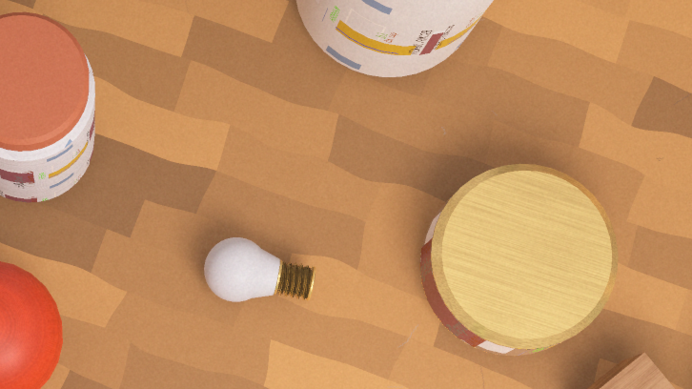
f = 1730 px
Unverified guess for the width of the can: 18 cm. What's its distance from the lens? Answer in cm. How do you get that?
Physical size ≈ 8.8 cm
Endpoints: (449, 330), (588, 191)
Size in pixels = √((588 - 449)² + (330 - 191)²) = 197 px
Depth = focal length × physical size / size in pixels = 1730 × 8.8 / 197 = 77.3 cm
